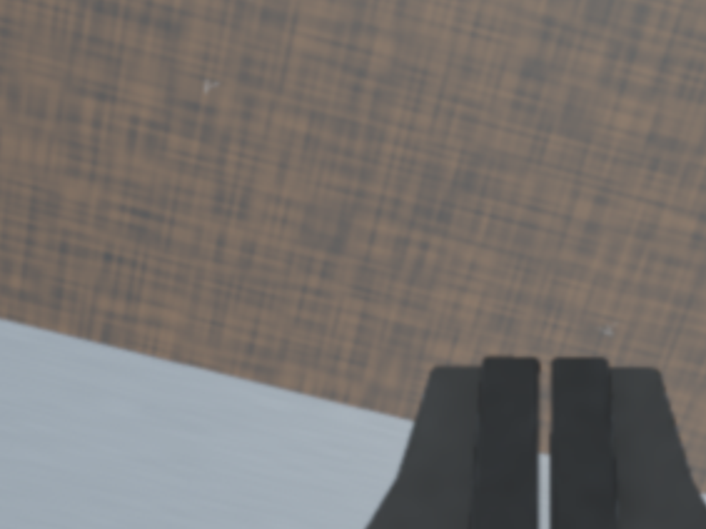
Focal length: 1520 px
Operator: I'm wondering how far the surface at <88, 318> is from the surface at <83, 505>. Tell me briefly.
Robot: They're about 92.9 cm apart.
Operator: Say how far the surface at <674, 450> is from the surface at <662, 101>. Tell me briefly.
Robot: roughly 22.3 cm
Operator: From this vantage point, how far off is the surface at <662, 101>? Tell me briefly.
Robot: Approximately 35.4 cm.
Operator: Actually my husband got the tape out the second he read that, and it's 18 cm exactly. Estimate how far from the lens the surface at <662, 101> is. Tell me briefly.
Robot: The stated value is 18 cm.
